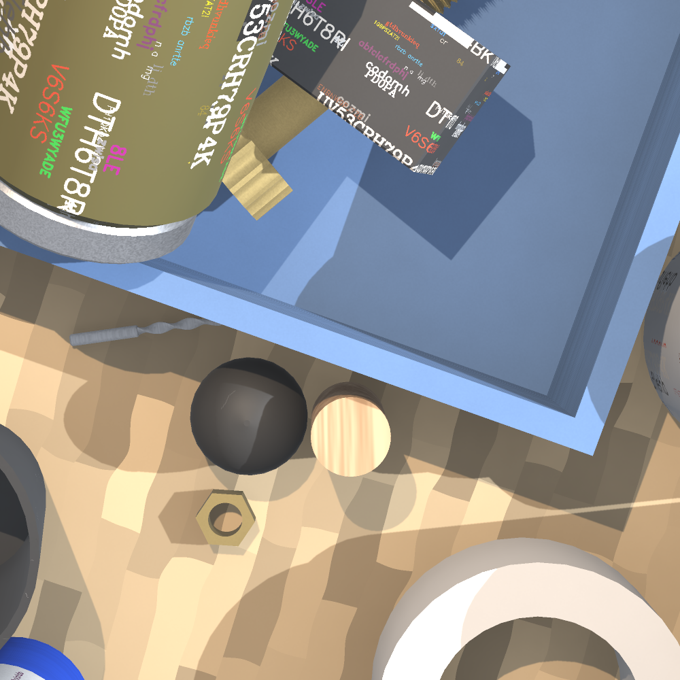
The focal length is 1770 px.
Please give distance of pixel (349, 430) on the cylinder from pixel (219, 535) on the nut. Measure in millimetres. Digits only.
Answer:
80
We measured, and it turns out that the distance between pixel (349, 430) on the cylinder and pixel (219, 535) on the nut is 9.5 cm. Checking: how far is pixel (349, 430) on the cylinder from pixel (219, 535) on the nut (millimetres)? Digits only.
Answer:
95
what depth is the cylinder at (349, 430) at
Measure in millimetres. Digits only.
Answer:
726
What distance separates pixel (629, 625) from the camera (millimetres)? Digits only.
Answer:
743
